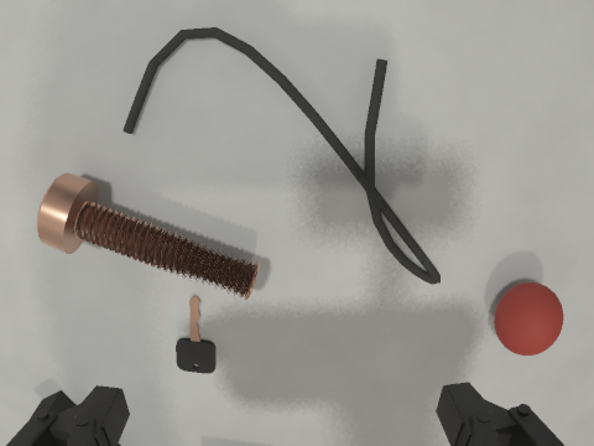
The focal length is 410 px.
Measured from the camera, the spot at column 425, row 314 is 226 millimeters away.
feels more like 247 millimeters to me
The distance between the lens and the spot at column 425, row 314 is 226 millimeters.
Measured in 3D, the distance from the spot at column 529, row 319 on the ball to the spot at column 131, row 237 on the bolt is 206 millimeters.
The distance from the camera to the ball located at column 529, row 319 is 189 millimeters.
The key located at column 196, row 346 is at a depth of 225 millimeters.
